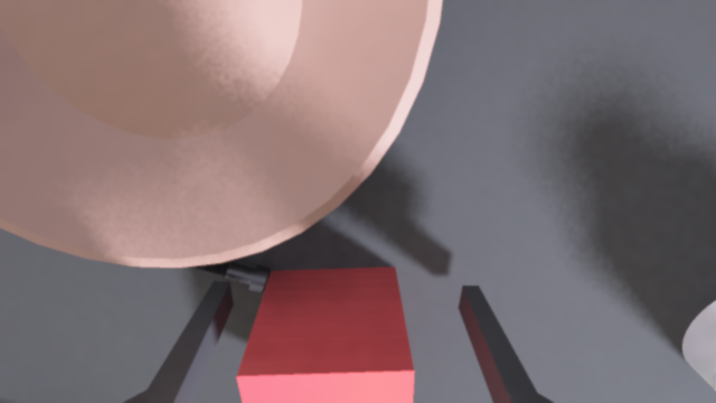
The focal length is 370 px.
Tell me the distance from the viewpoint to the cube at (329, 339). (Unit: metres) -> 0.106
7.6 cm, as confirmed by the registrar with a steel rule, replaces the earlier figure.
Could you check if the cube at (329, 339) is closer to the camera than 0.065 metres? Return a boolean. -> false
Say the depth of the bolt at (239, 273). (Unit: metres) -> 0.092
